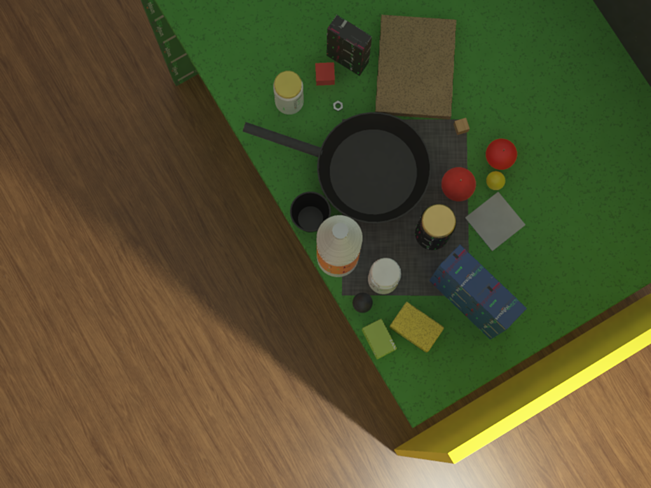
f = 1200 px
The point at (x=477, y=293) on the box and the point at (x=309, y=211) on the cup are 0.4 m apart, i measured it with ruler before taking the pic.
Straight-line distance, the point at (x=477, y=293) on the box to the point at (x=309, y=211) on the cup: 0.4 m.
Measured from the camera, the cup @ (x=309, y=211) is 2.33 m away.
